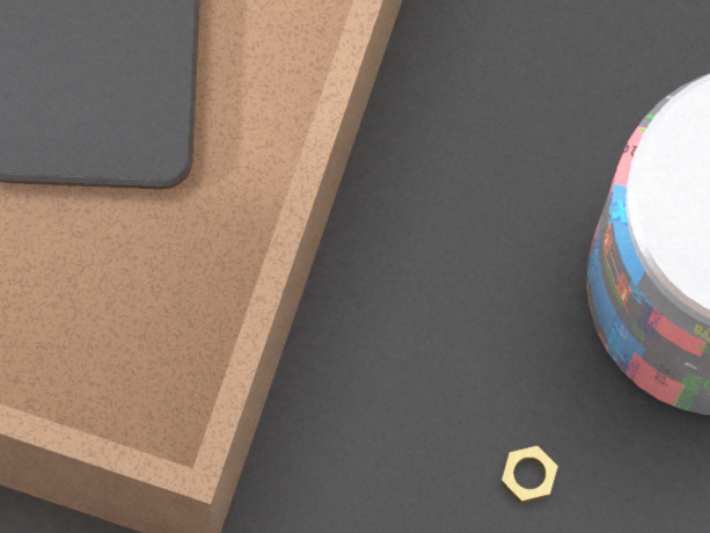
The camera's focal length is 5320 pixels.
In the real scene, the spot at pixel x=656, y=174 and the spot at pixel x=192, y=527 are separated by 0.2 metres, point to point.
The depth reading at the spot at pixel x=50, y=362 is 1.7 metres.
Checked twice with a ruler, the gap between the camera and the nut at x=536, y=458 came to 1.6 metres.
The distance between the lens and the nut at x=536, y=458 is 1.6 metres.
